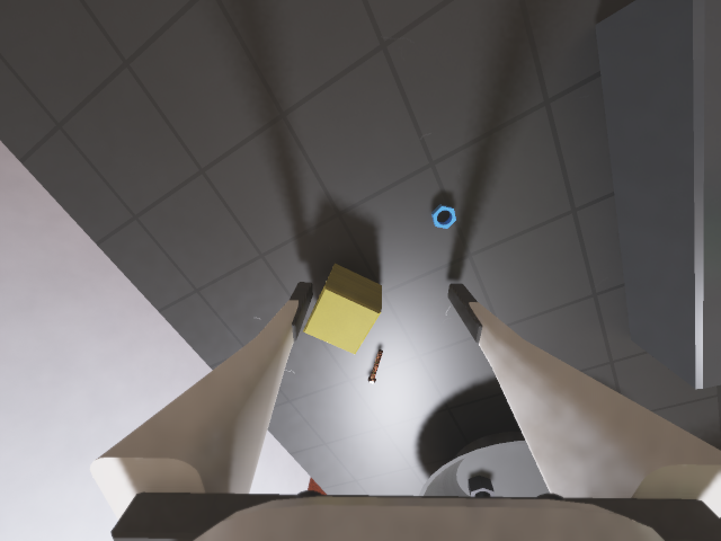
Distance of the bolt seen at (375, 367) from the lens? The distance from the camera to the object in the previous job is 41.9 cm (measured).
Looks like 16.6 cm.

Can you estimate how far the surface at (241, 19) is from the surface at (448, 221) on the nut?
Roughly 11.8 cm.

